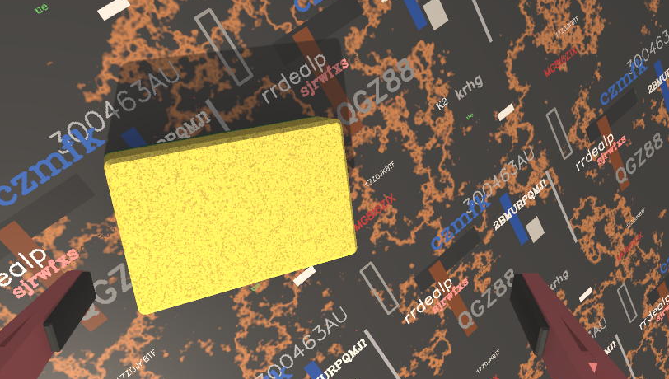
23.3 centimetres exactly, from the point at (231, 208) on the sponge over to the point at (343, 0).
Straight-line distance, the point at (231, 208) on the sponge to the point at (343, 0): 23.3 centimetres.
